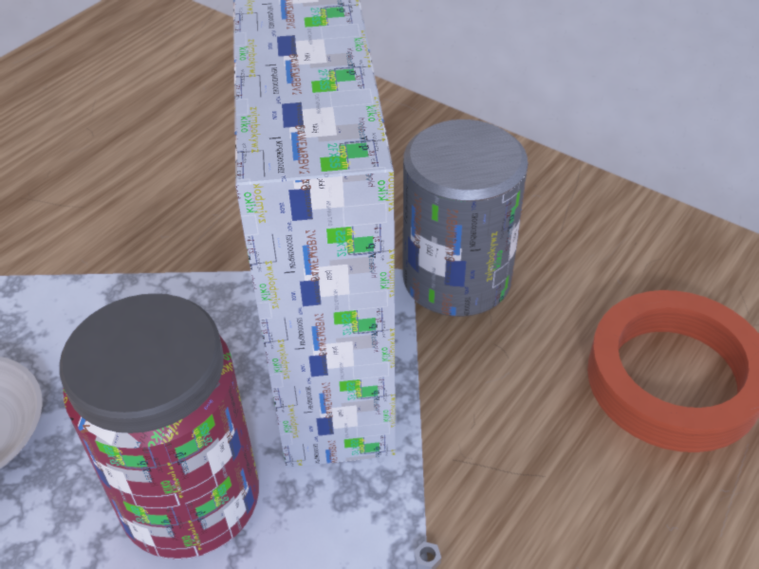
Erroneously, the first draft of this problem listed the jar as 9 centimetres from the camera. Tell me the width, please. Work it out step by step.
Depth ≈ 41.5 cm
Opposite edges: (90, 460), (238, 390)
Span in the image = √((238 - 90)² + (460 - 390)²) = 164 px
Focal length ≈ 890 px
Actual span = depth × span in the image / focal length = 41.5 × 164 / 890 = 7.6 cm
